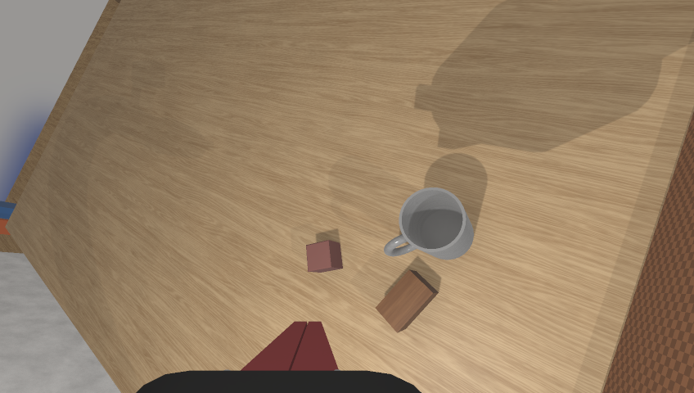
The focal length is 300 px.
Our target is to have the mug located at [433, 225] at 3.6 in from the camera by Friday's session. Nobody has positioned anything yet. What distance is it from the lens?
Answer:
15.9 in.
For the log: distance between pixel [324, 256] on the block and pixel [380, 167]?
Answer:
6.3 in.
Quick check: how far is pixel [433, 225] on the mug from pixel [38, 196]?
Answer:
50.4 in.
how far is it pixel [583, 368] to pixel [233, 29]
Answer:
35.4 in.
